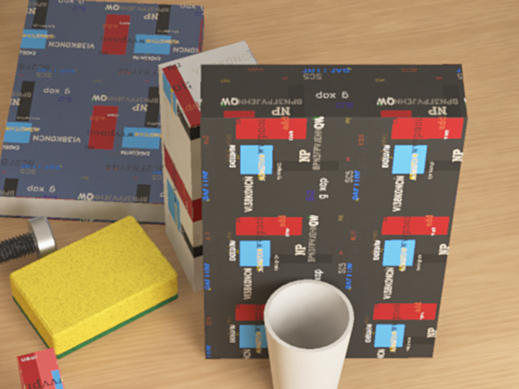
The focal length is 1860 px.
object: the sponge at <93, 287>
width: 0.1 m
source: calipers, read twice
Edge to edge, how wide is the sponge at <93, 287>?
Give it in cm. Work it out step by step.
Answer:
Real size = 10.0 cm (given)
There's nothing to calculate: the width is 10.0 cm.
